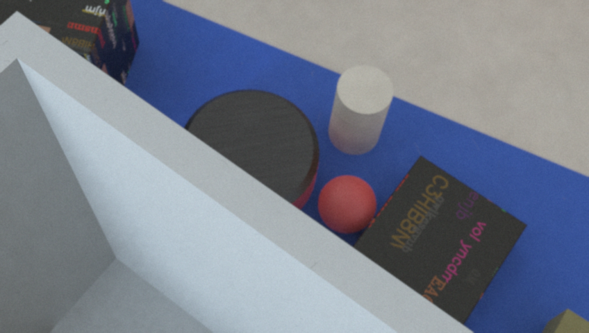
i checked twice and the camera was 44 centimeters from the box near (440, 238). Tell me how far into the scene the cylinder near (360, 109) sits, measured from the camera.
The depth is 44.4 centimeters.
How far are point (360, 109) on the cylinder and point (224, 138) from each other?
I get 8.2 centimeters.
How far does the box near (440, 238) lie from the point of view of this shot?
That's given as 44 centimeters.
